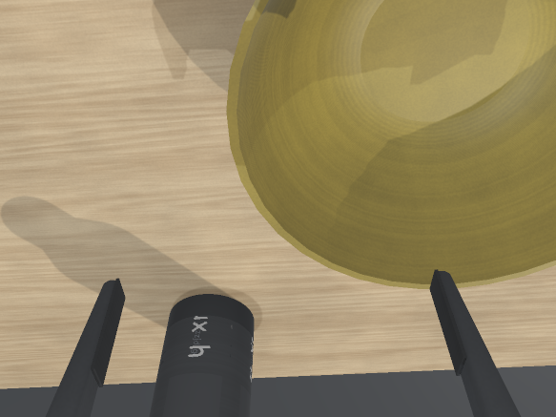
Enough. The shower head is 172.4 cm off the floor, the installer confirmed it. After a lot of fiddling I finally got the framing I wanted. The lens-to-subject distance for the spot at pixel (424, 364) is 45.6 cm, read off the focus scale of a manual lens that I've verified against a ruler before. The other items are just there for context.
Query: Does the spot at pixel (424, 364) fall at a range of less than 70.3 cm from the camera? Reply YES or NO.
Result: YES
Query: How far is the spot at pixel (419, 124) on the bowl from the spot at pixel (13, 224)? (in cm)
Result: 26.6 cm
